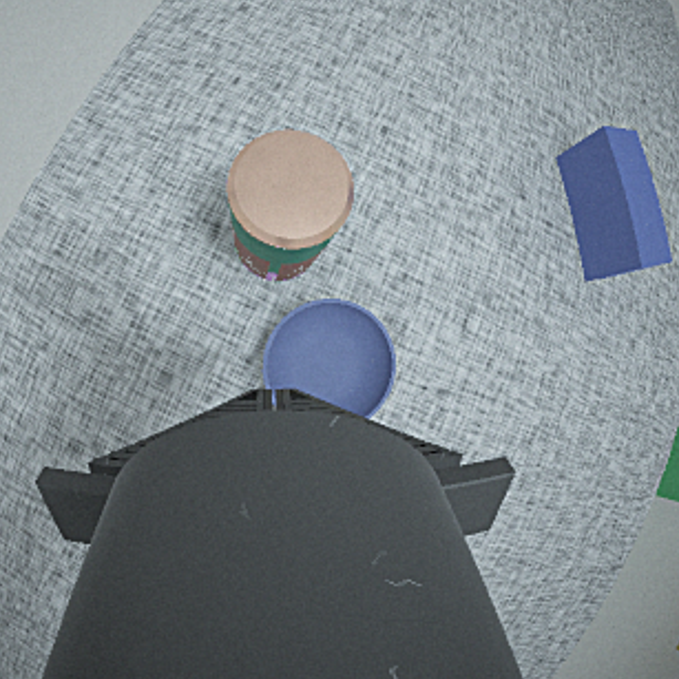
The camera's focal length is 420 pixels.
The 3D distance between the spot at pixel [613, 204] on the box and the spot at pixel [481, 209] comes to 13.3 centimetres.
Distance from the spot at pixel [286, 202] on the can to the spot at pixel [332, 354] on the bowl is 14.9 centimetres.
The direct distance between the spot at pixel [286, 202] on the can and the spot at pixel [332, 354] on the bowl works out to 14.9 centimetres.
